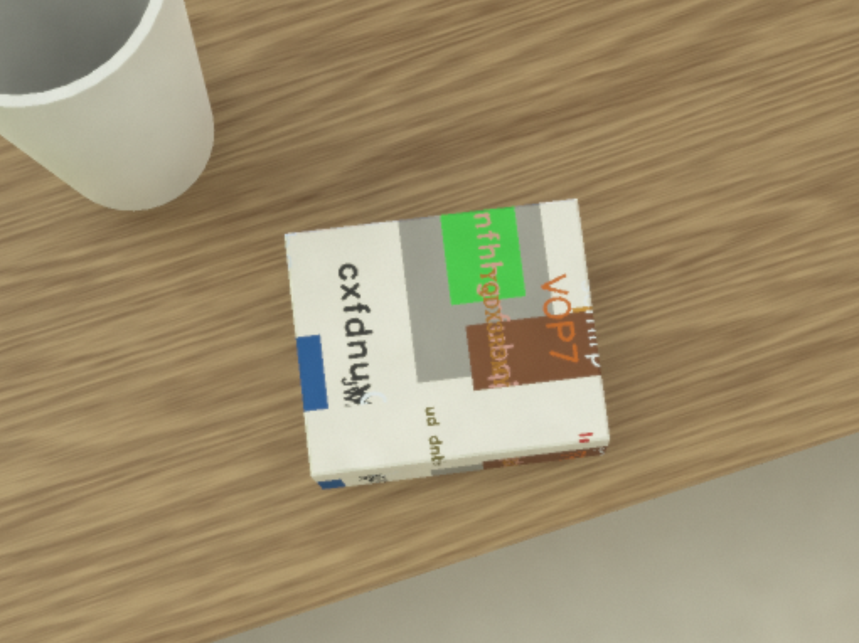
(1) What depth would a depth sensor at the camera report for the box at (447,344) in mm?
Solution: 441 mm
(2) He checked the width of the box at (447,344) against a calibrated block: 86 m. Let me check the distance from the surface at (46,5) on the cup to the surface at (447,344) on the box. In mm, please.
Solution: 151 mm
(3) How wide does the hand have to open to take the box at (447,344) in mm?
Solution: Roughly 86 mm. The 86 m figure must have the wrong number or unit.
